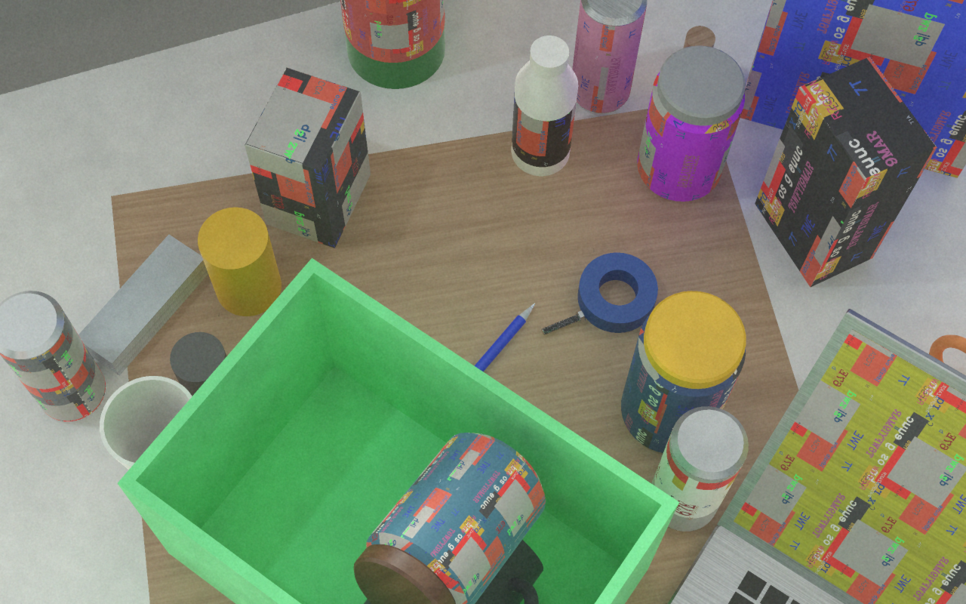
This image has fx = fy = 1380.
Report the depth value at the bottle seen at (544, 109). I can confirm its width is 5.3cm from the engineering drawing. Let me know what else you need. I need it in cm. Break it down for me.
Actual span ≈ 5.3 cm, as given
Opposite edges: (514, 103), (575, 107)
Apparent span = √((575 − 514)² + (107 − 103)²) = 61 px
Distance from the camera = focal length × actual span ÷ apparent span = 1380 × 5.3 ÷ 61 = 119.9 cm
